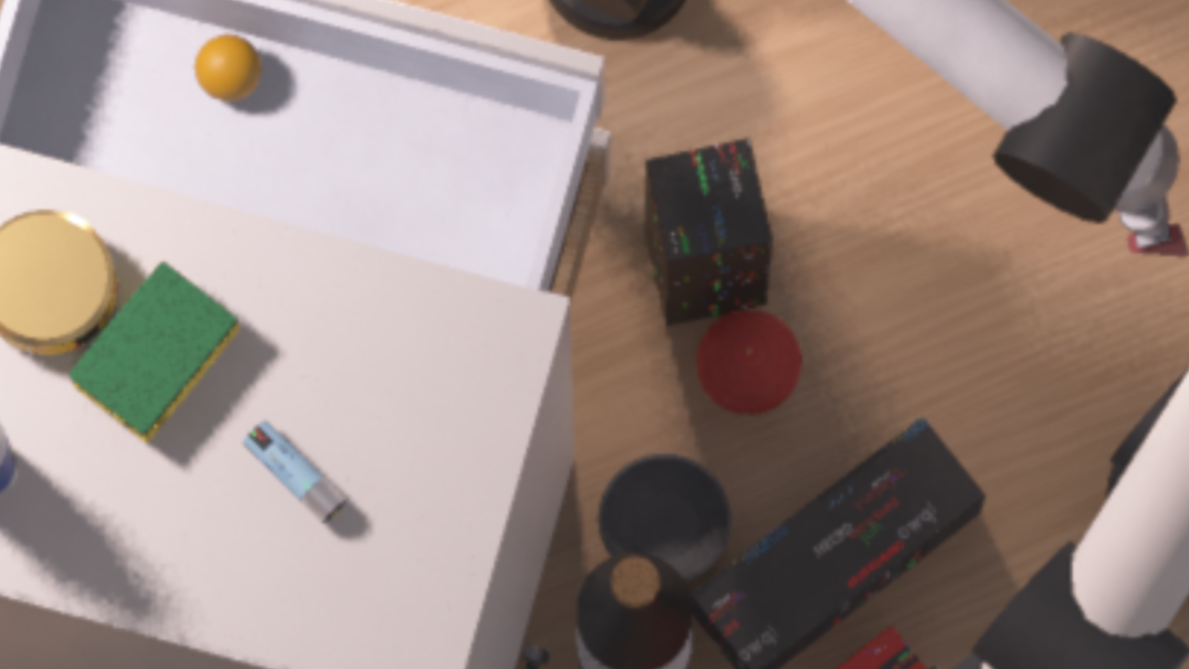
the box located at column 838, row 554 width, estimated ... 0.08 metres
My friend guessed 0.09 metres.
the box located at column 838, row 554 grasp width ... 0.08 metres
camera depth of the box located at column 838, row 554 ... 4.83 metres
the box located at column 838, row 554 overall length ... 0.2 metres
